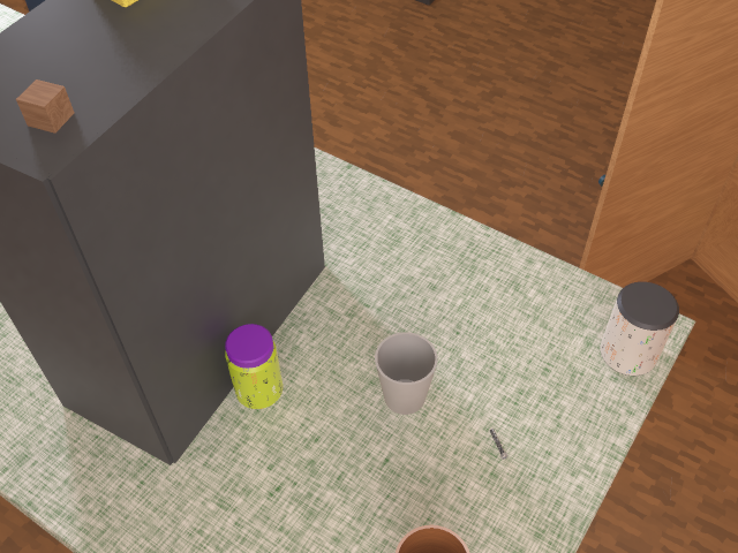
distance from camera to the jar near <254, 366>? Approximately 37.8 inches.
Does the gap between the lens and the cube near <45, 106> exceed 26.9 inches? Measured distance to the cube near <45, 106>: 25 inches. No.
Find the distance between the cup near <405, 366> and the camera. That's 40.9 inches.
